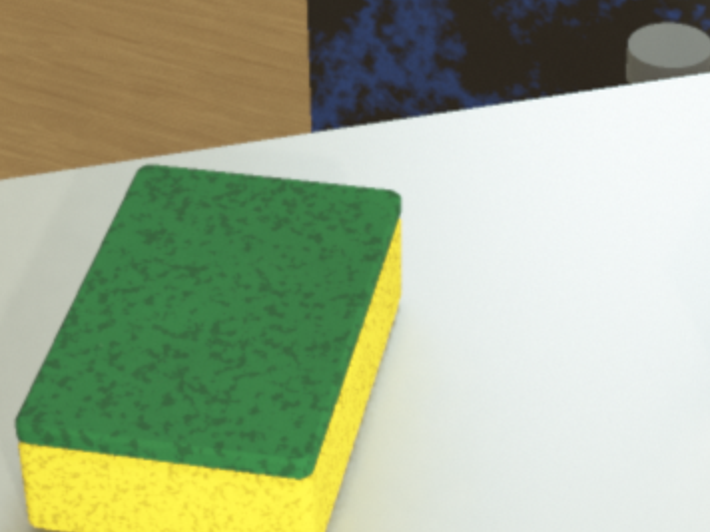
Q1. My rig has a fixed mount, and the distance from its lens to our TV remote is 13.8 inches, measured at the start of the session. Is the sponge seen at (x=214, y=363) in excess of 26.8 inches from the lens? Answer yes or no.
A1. no

